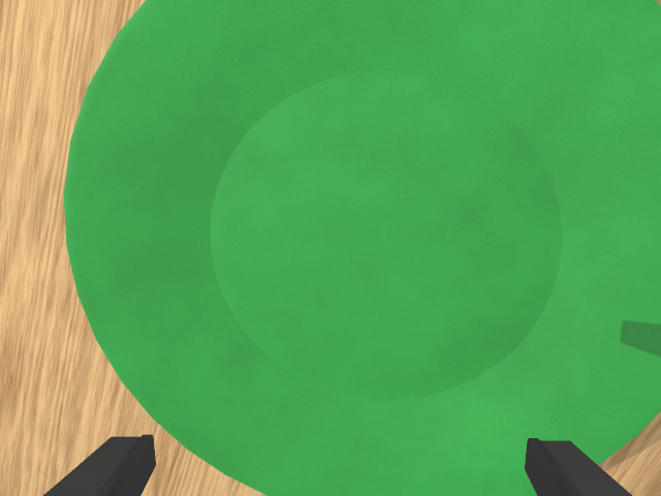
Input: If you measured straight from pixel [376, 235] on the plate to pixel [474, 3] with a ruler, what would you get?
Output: 8.7 cm.
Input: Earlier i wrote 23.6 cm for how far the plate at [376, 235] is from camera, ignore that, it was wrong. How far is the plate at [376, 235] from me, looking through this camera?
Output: 22 cm.
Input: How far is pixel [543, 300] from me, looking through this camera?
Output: 22.1 cm.
